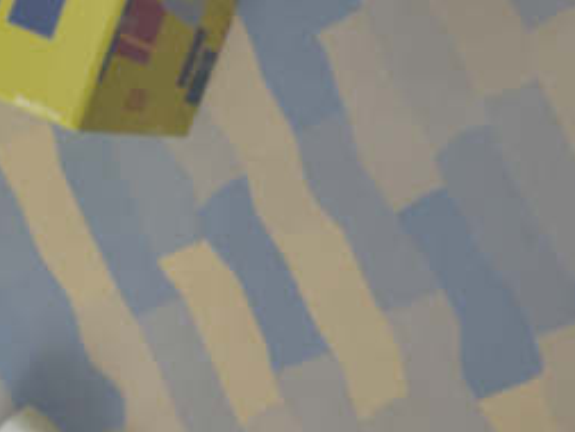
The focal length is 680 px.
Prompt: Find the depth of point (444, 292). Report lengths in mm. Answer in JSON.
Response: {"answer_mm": 141}

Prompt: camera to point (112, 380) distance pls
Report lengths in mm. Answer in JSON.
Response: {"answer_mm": 151}

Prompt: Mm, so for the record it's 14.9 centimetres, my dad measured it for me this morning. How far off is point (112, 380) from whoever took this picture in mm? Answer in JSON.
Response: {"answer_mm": 149}

